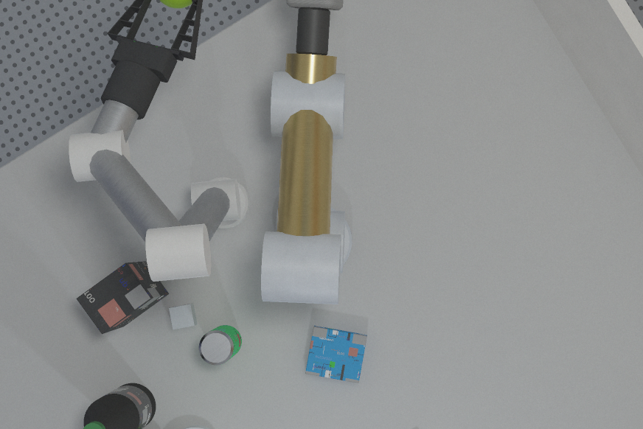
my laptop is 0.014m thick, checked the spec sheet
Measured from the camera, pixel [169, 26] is 2.77m away.
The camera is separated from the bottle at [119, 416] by 1.87m.
